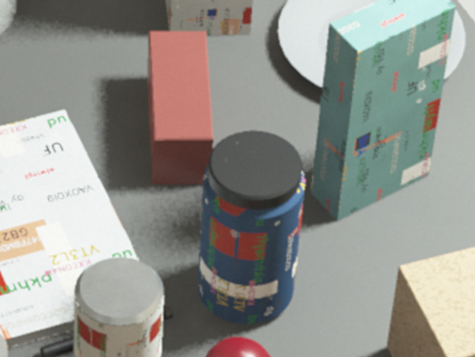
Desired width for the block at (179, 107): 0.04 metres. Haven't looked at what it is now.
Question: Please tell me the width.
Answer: Approximately 0.05 metres.

